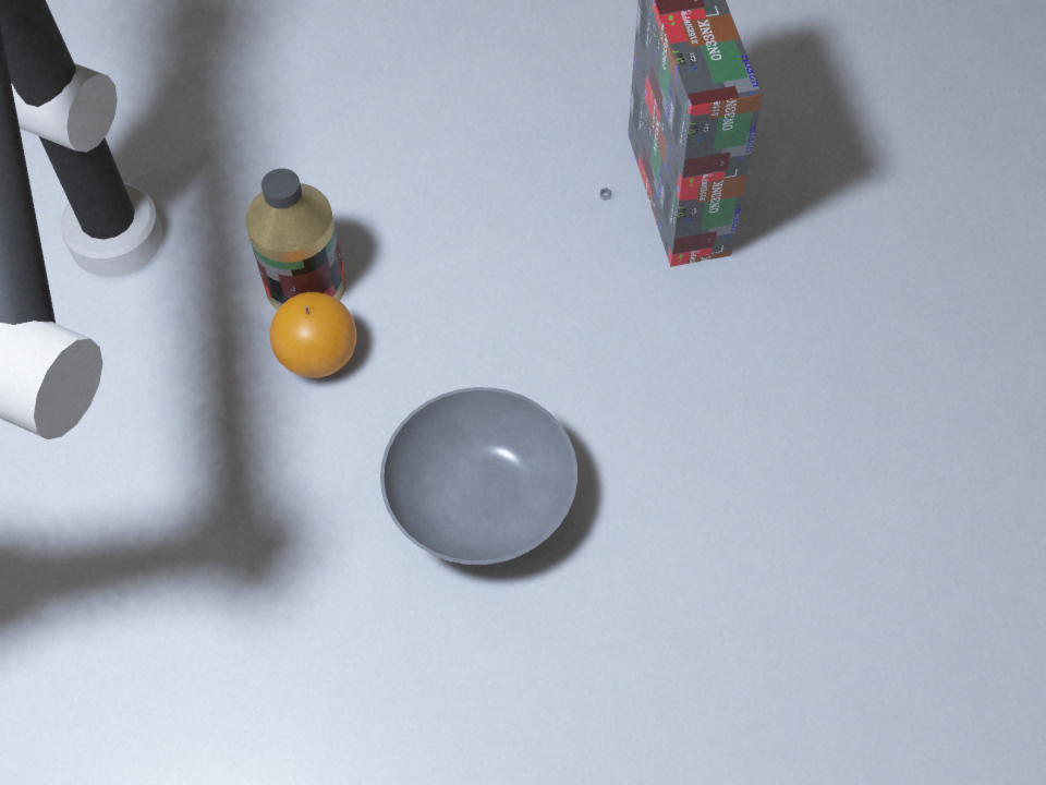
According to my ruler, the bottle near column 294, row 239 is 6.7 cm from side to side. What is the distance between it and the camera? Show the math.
Physical span = 6.7 cm (as stated)
Opposite edges: (252, 246), (334, 229)
Span in the image = √((334 - 252)² + (246 - 229)²) = 84 px
Focal length ≈ 1460 px
Distance from the camera = focal length × physical span / span in the image = 1460 × 6.7 / 84 = 116.5 cm
